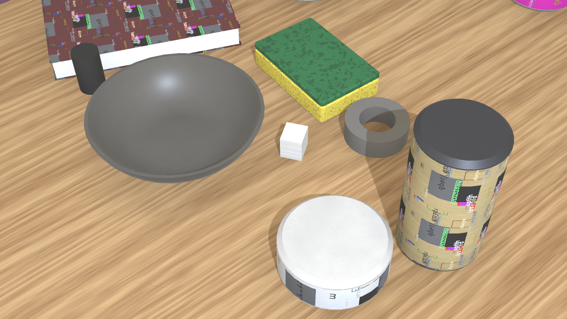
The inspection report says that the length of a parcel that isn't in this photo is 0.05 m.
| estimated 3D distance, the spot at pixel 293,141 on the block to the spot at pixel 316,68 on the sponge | 0.09 m |
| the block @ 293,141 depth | 0.62 m |
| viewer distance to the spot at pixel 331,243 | 0.53 m |
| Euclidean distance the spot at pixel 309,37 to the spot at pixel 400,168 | 0.16 m |
